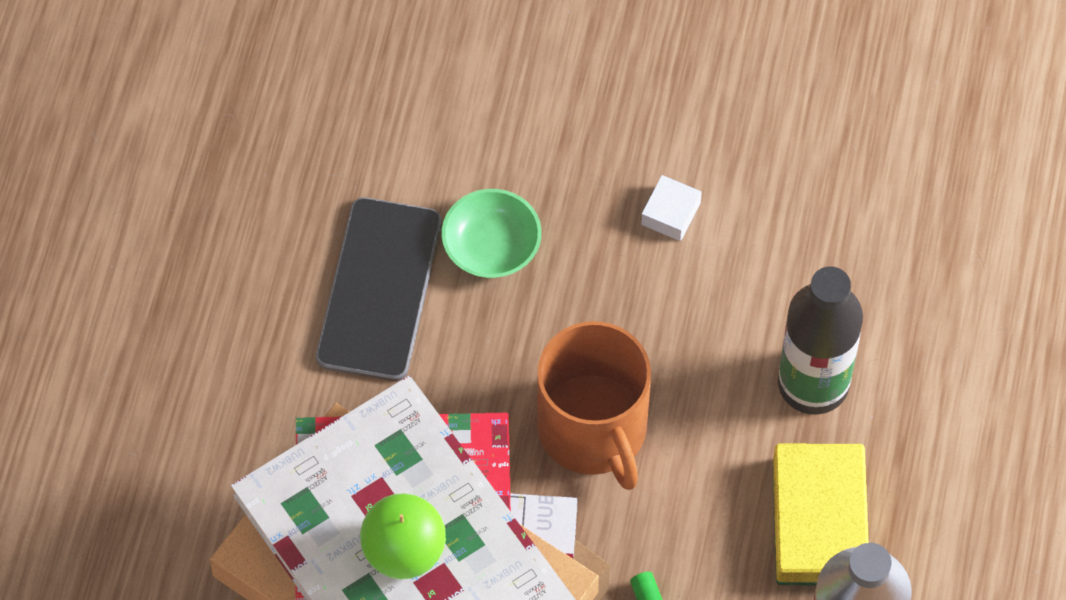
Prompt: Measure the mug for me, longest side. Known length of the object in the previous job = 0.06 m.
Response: 0.12 m

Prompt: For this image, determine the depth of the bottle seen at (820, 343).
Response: 2.73 m

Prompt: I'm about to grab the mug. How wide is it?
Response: 0.08 m

